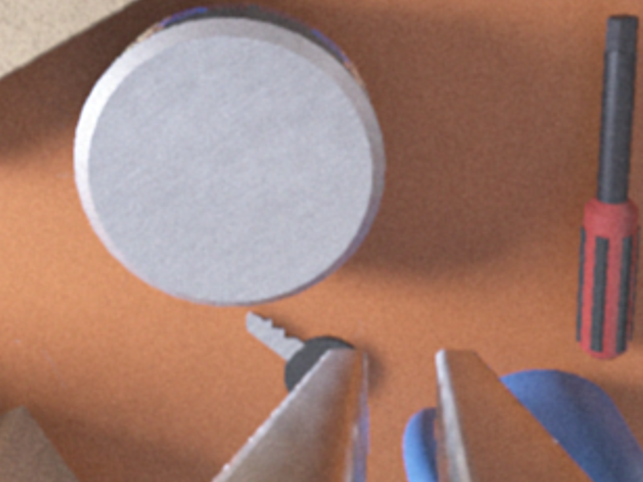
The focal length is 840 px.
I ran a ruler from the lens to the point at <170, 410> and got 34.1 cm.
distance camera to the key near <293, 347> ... 32.7 cm.
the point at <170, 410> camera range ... 34.1 cm.
